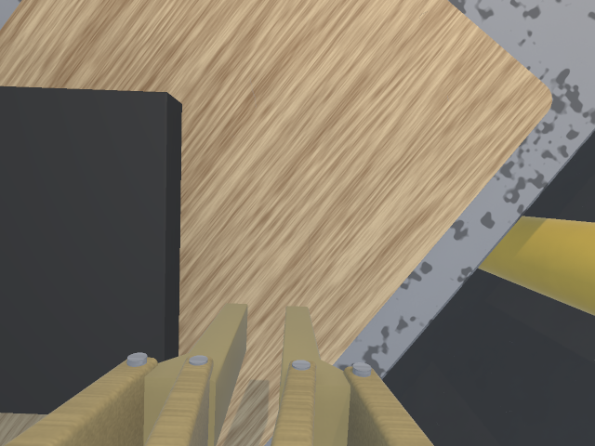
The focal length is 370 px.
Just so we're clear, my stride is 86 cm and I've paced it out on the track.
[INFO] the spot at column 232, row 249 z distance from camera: 18 cm
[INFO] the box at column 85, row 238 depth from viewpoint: 16 cm
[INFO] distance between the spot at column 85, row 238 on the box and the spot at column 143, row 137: 5 cm
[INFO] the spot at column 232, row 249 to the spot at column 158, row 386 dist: 9 cm
